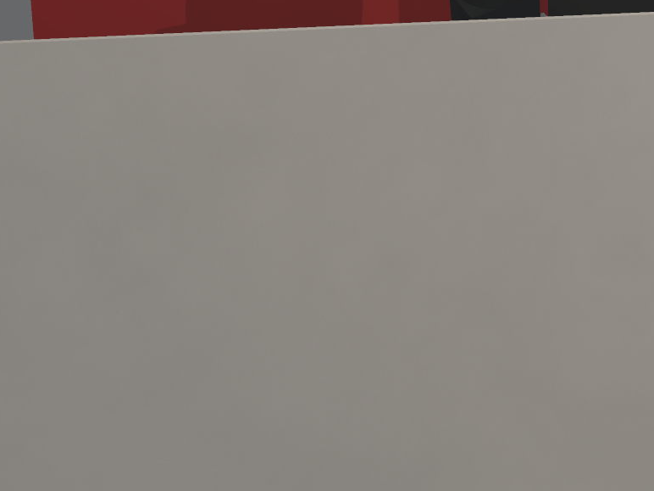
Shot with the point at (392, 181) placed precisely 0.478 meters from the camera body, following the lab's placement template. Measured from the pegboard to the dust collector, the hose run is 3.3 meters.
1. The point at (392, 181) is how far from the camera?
You said it's 0.478 meters.
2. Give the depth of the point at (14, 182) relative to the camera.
The camera is 0.47 meters from the point at (14, 182).
